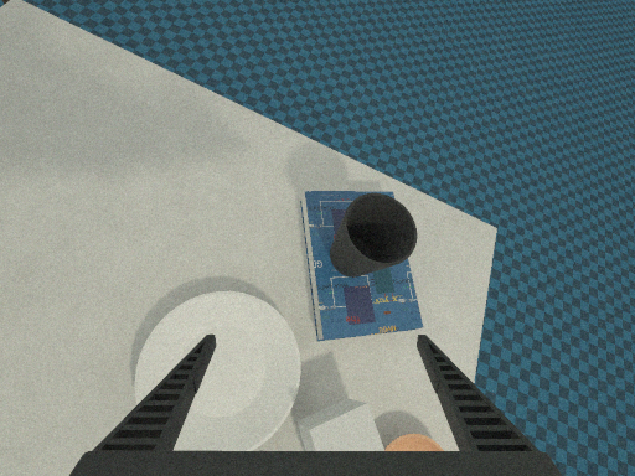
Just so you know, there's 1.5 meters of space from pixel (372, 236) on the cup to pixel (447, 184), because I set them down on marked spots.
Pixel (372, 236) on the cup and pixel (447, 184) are 1.5 meters apart.
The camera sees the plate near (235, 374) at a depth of 0.358 meters.
